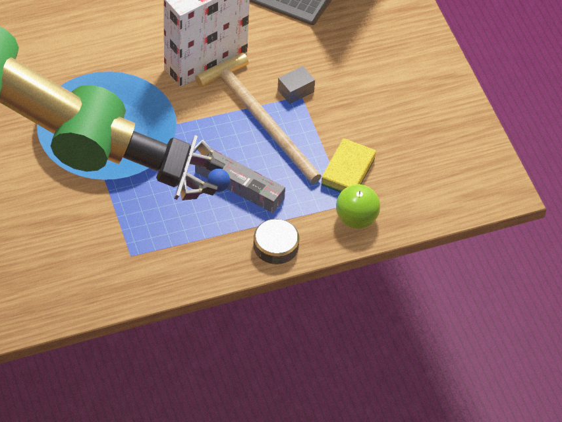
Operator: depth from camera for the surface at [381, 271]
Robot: ~4.77 metres.
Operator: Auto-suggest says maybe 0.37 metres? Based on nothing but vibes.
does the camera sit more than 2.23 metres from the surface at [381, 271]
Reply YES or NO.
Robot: YES.
